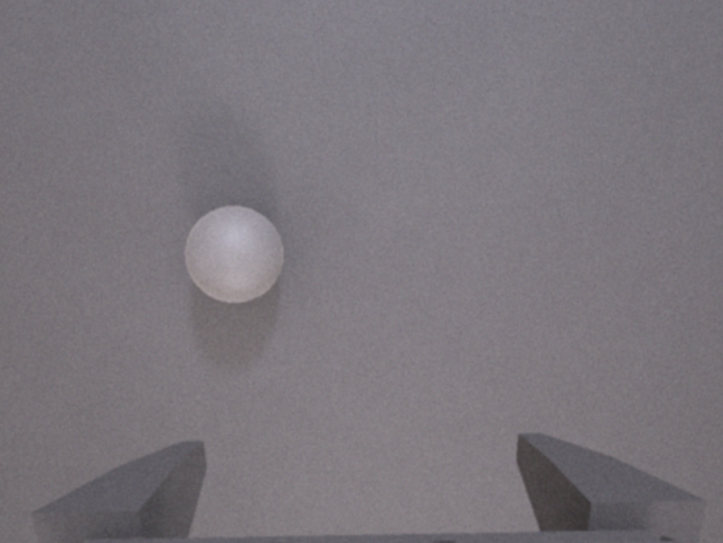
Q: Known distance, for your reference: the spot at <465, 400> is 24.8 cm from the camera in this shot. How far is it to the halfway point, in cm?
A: 12.4 cm
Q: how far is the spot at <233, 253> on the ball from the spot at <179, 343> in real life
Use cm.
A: approx. 7.6 cm
